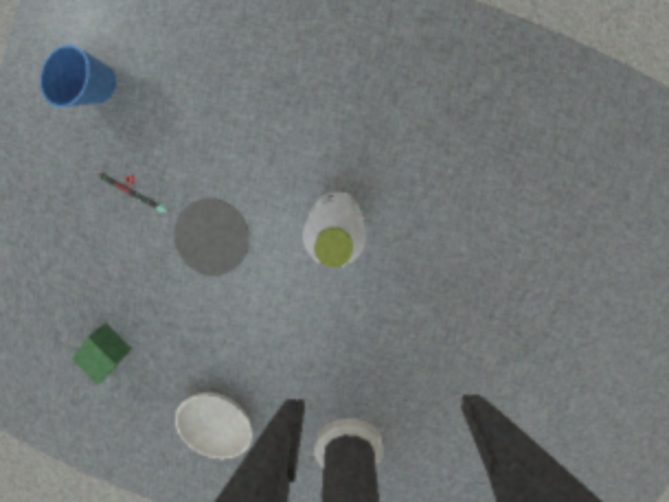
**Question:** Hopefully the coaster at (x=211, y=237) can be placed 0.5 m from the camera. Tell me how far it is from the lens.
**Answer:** ~0.49 m.

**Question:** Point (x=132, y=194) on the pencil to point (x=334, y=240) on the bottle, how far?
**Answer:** ~0.28 m.

